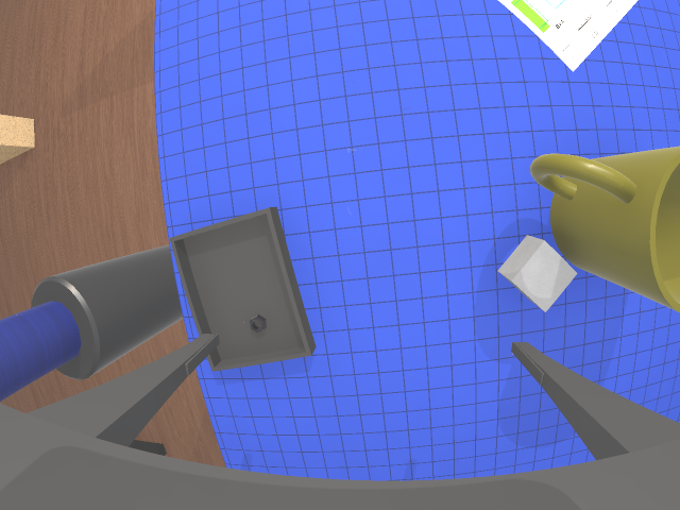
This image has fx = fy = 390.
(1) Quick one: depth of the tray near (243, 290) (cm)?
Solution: 24.5 centimetres.
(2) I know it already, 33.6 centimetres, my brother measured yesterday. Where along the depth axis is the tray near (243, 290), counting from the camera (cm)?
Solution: 33.6 centimetres.
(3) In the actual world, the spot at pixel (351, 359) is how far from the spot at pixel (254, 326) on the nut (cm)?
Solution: 9.1 centimetres.
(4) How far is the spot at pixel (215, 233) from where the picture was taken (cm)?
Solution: 33.1 centimetres.
